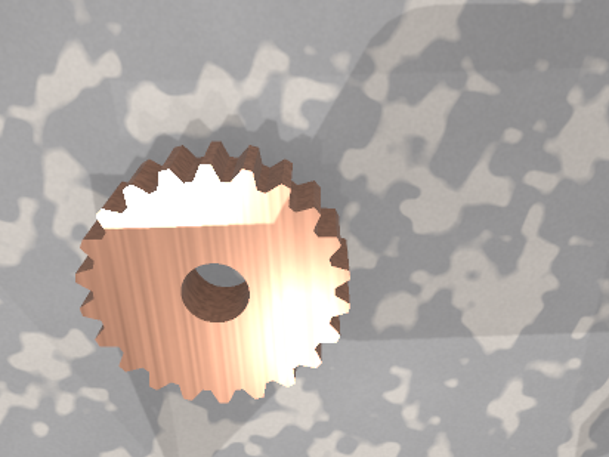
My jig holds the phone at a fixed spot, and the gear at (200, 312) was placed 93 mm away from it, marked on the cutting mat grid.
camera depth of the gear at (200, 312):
93 mm
